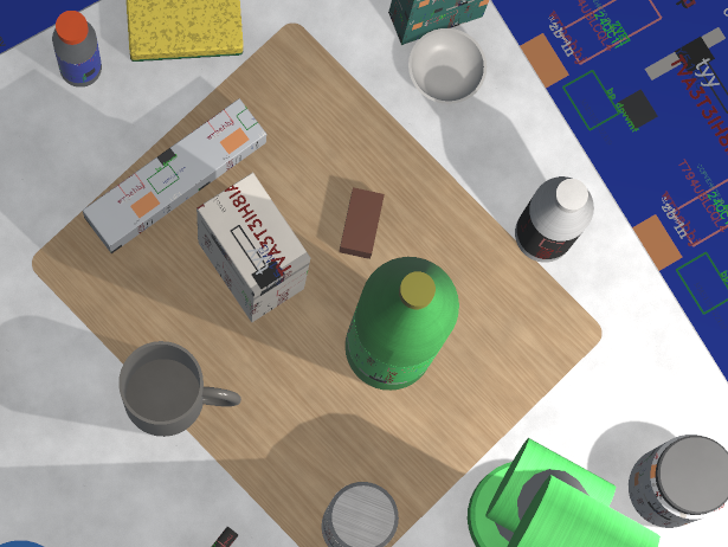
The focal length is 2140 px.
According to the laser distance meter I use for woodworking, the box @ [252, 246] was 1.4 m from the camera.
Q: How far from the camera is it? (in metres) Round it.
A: 1.4
